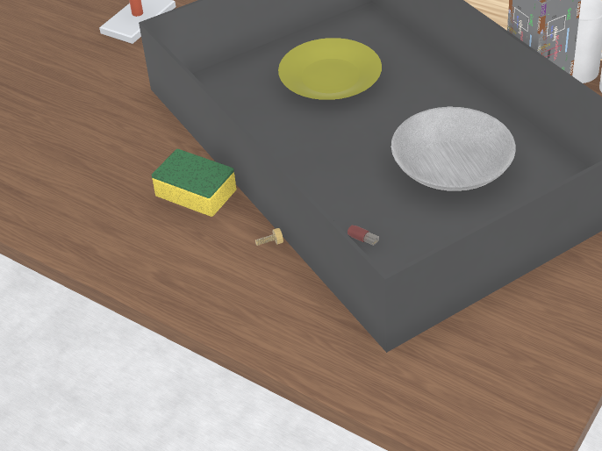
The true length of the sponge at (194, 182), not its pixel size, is 0.3 ft.
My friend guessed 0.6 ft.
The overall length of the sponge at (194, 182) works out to 0.3 ft.
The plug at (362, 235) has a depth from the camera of 4.5 ft.
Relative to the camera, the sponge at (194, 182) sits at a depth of 4.7 ft.
